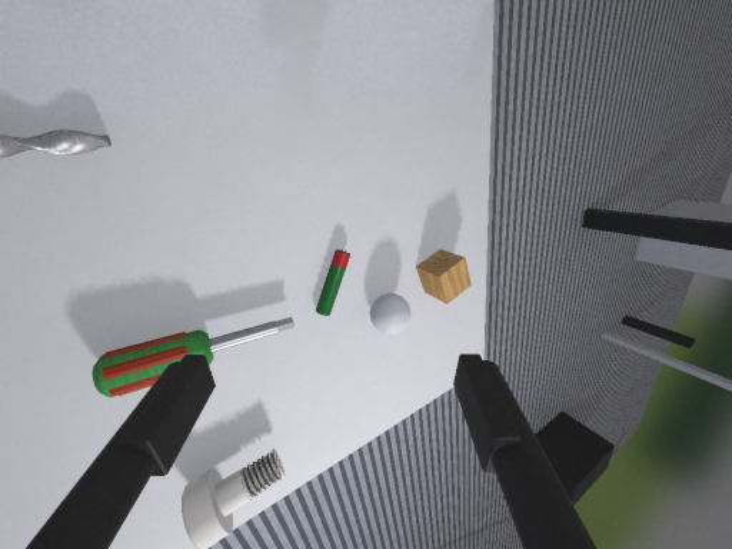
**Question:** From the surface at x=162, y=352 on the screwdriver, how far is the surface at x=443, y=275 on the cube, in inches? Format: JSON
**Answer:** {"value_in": 6.9}

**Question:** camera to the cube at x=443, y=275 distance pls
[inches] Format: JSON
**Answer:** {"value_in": 8.4}

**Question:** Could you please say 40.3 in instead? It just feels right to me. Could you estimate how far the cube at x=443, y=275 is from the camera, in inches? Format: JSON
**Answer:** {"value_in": 8.4}

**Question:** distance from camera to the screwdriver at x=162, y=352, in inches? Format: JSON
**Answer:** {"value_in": 5.6}

